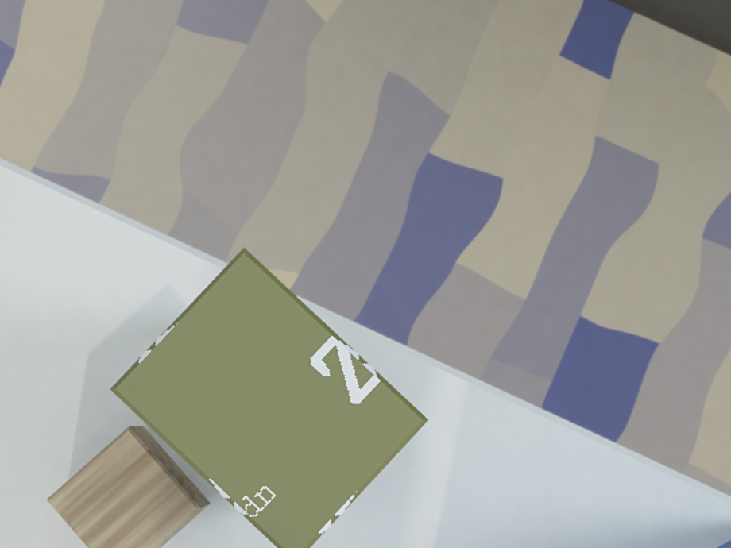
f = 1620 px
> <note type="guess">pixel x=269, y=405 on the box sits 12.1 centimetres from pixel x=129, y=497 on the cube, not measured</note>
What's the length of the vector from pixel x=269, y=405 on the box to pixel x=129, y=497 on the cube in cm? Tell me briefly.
~16.7 centimetres
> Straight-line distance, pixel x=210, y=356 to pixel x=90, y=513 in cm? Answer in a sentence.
I'd say 16.9 centimetres.
